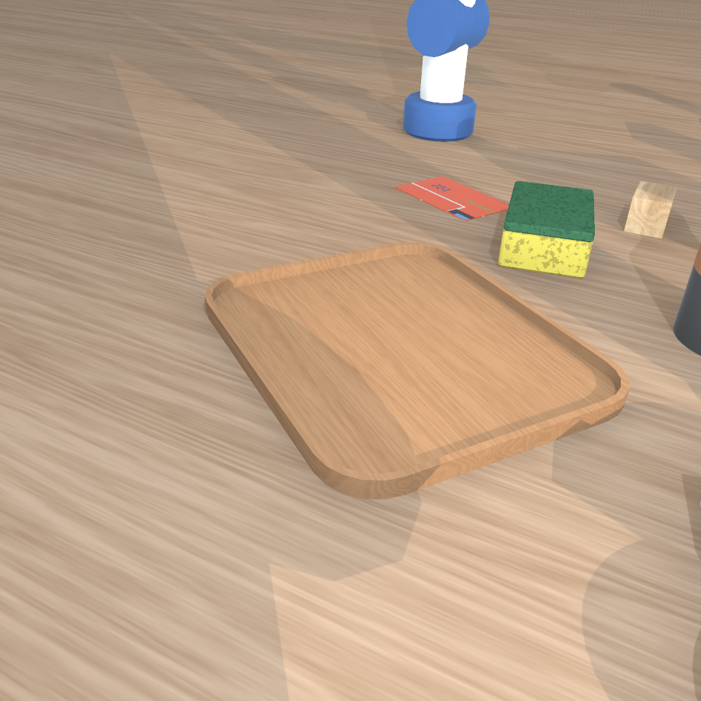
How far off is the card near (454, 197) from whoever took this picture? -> about 560 mm
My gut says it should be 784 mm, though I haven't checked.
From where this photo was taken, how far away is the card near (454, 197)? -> about 560 mm
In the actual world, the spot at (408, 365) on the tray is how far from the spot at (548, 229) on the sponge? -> about 151 mm
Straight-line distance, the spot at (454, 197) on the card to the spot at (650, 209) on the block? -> about 147 mm
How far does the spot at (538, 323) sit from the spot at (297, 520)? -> about 191 mm
